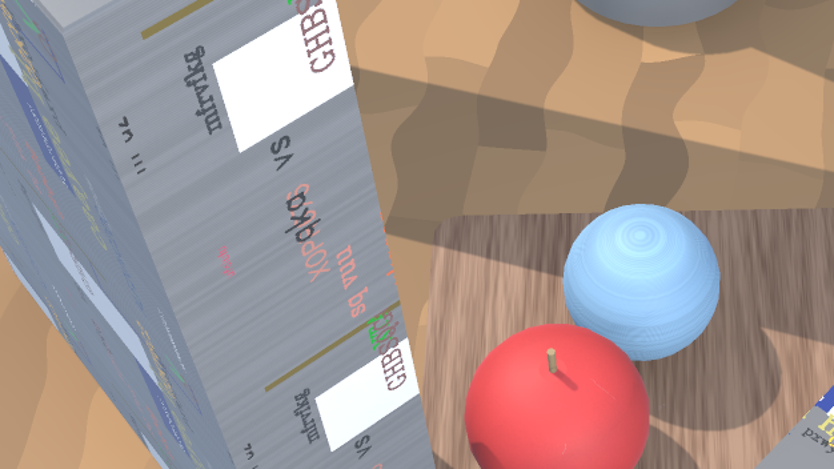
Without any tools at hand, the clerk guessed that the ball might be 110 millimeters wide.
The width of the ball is 51 millimeters.
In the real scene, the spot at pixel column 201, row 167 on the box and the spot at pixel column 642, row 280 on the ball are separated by 236 millimeters, point to point.
